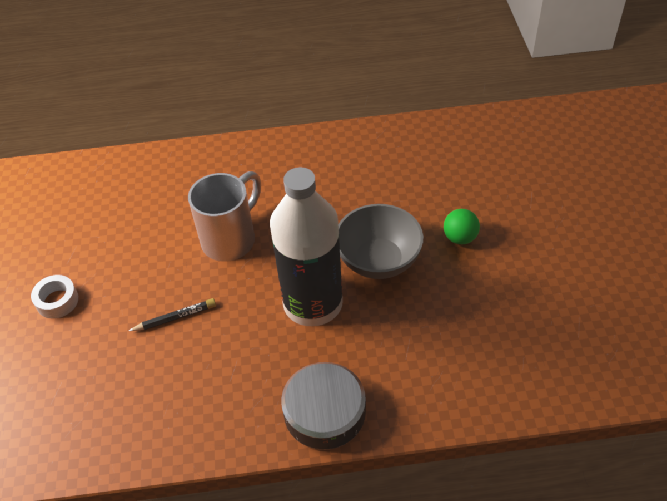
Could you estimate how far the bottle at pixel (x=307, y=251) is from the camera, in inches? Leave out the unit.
30.9
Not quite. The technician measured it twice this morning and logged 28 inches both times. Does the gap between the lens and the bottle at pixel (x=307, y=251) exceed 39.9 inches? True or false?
False.
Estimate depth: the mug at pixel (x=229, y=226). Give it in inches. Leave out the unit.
32.3
